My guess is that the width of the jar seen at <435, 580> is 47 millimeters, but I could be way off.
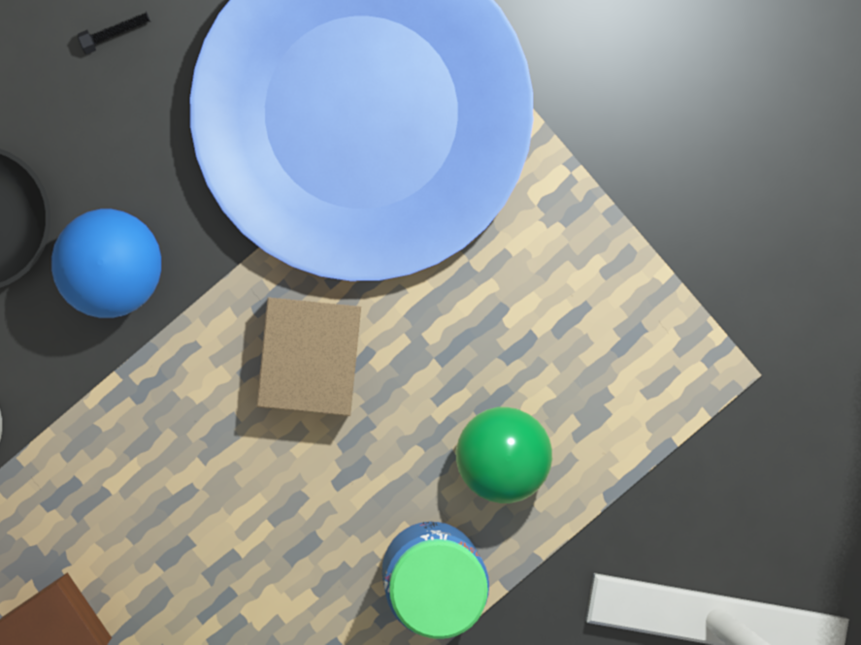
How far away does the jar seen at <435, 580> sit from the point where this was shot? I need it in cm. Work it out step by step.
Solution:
True span ≈ 5.9 cm
Endpoints: (388, 602), (480, 557)
Span in pixels = √((480 - 388)² + (602 - 557)²) = 102 px
Focal length ≈ 2010 px
Depth = focal length · true span / span in pixels = 2010 · 5.9 / 102 = 116.3 cm
